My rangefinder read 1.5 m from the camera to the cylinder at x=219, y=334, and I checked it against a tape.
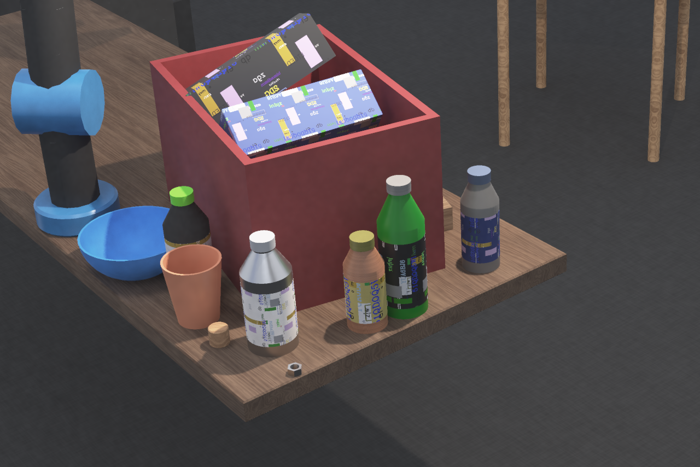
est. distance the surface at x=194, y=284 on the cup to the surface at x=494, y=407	0.92 m
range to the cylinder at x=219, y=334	1.5 m
